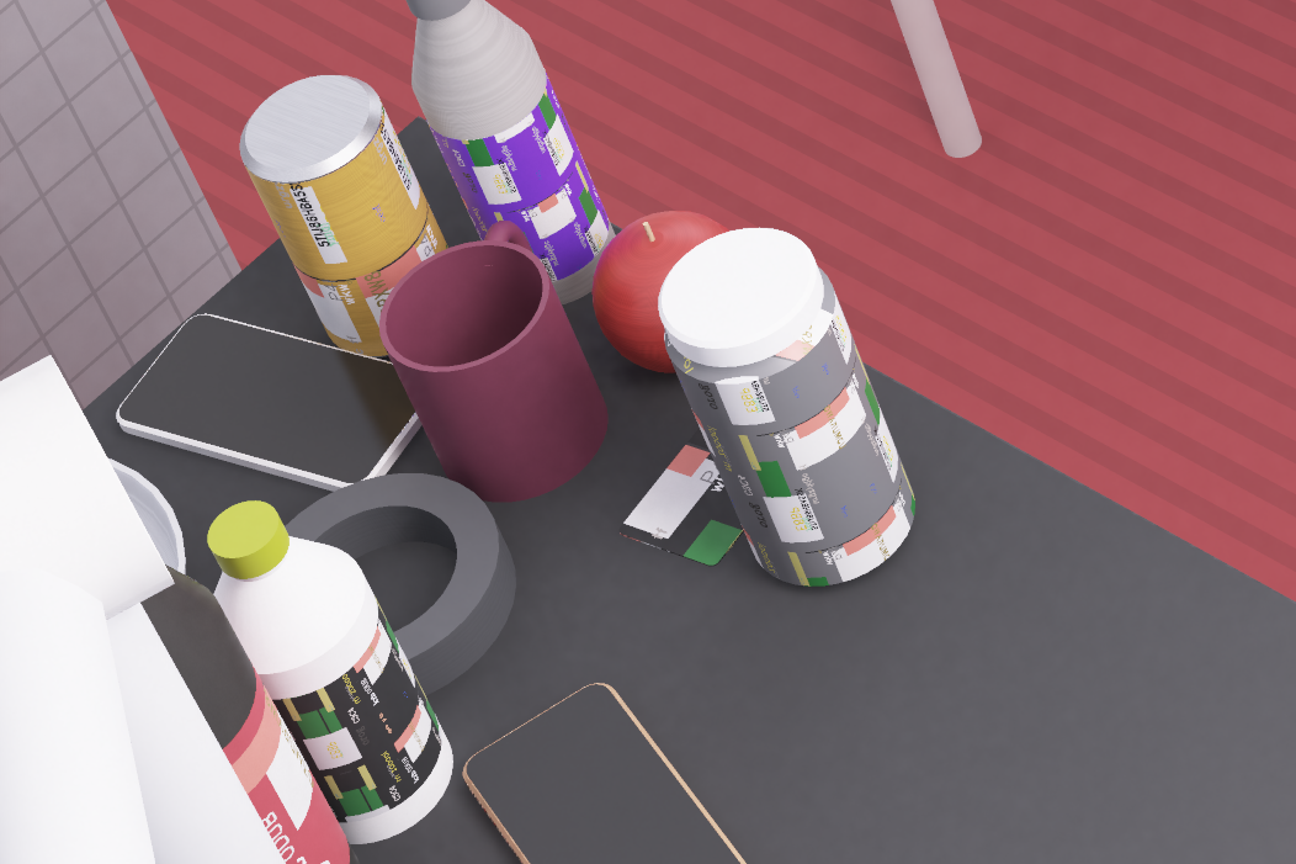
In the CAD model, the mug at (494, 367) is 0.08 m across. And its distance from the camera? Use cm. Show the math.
True size = 8.0 cm, as given
Endpoints: (415, 408), (573, 332)
Apparent size = sqrt((573 - 415)^2 + (408 - 332)^2) = 175 px
Focal length: about 5280 px
Depth = focal length * true size / apparent size = 5280 * 8.0 / 175 = 241.4 cm
